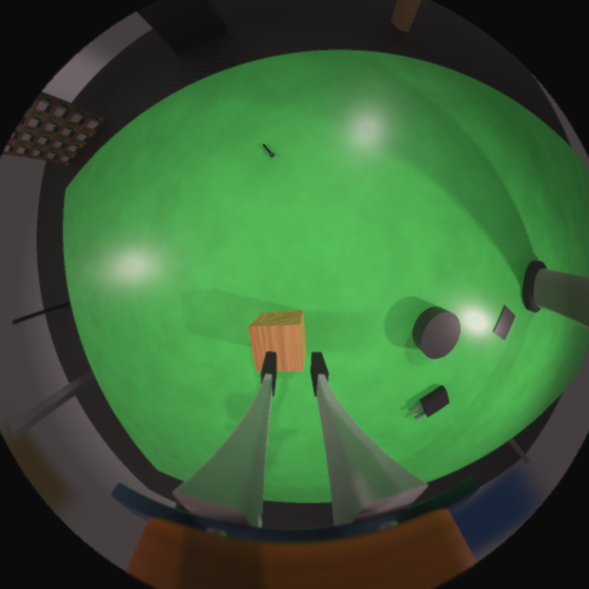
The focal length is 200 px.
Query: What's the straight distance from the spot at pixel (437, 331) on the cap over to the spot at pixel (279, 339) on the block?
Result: Approximately 6.8 inches.
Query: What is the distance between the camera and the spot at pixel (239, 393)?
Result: Roughly 10.1 inches.
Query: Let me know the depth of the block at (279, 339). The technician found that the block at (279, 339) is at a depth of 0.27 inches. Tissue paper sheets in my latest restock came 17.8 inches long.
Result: I think there's been a mix-up: it looks like 7.1 inches, not 0.27 inches.
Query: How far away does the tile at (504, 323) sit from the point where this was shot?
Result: 7.5 inches, roughly.
